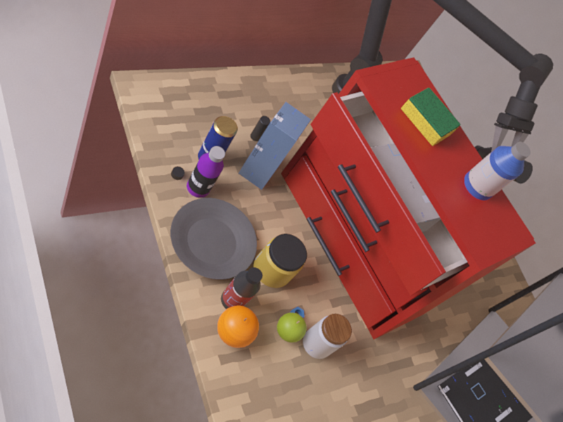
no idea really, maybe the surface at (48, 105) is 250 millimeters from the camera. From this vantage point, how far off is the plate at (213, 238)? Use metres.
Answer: 1.47m
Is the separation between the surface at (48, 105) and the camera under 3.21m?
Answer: yes
